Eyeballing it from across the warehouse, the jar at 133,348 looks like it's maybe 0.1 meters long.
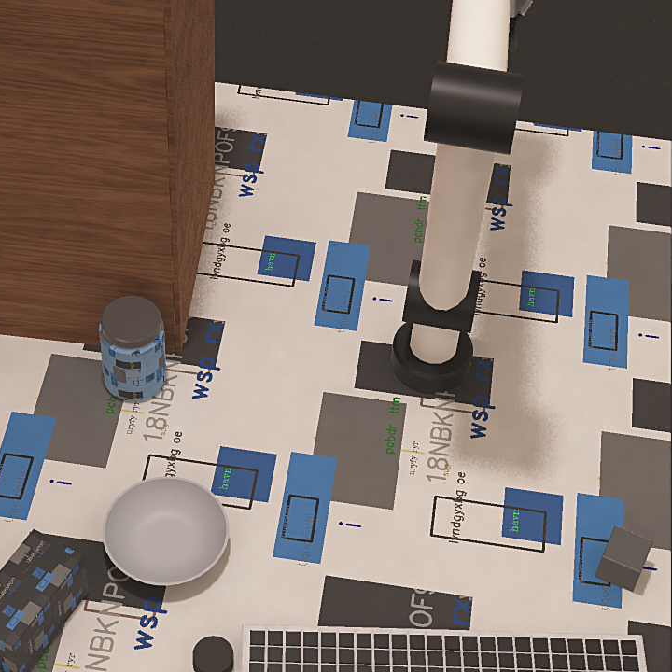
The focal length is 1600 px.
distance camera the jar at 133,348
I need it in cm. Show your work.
Physical span ≈ 13.0 cm
Opposite edges: (129, 296), (136, 401)
Span in the image = sqrt((136 - 129)^2 + (401 - 296)^2) = 105 px
Depth = focal length * physical span / span in the image = 1600 * 13.0 / 105 = 198.1 cm
